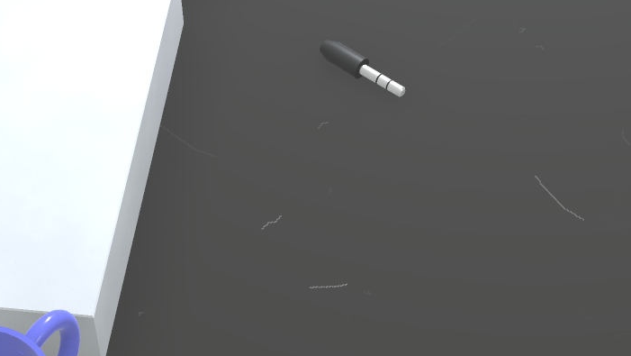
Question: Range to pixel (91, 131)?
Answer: 43.7 inches

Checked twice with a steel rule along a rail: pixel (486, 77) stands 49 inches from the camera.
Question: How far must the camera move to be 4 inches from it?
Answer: 45 inches

